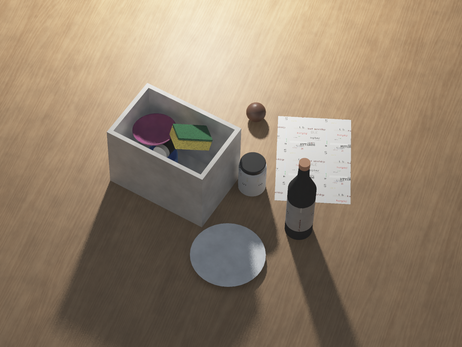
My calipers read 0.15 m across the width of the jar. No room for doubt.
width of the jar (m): 0.15
